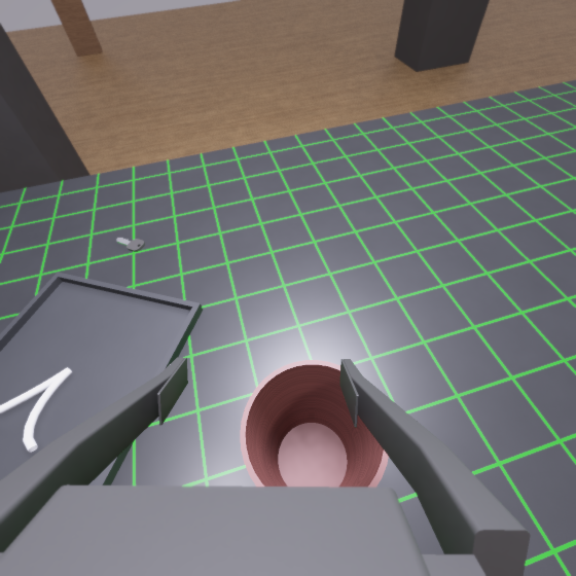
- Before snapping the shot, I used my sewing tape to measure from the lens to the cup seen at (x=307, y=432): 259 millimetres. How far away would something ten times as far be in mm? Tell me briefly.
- That comes to 2590 millimetres.
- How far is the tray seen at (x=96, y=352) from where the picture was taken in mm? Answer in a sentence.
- The tray seen at (x=96, y=352) is at a depth of 313 millimetres.
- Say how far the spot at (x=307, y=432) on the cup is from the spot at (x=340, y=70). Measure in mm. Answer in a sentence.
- Measured in 3D, the distance from the spot at (x=307, y=432) on the cup to the spot at (x=340, y=70) is 2600 millimetres.
